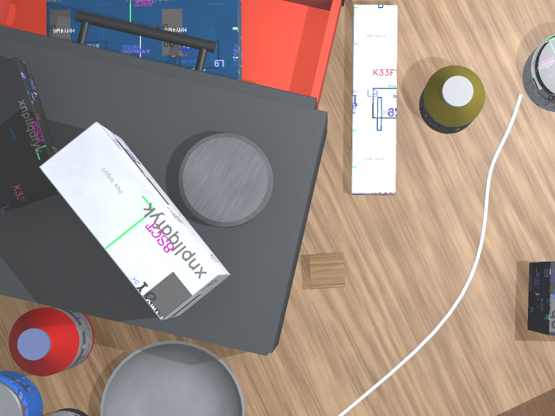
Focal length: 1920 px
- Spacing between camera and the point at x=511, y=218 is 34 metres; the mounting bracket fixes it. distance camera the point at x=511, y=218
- About 2 metres, going by the photo. Is 34 metres a typo?
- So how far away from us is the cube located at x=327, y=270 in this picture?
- 1.97 metres
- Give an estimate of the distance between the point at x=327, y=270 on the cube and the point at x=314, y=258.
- 0.02 metres
